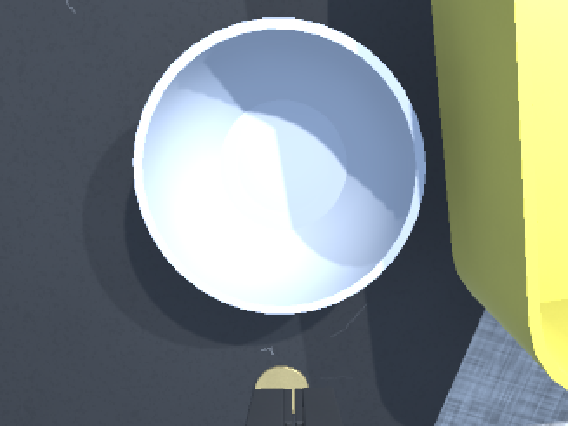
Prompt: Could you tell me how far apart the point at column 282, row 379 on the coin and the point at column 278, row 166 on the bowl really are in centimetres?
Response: roughly 9.2 cm

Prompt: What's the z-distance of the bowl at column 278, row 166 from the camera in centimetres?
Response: roughly 21 cm

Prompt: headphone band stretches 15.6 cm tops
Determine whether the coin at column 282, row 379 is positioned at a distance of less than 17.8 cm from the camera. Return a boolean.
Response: false

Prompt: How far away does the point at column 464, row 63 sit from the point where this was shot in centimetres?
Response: roughly 17 cm

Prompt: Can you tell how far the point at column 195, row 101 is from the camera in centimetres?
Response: roughly 19.1 cm

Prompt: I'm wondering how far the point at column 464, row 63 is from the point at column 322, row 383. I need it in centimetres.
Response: roughly 14 cm

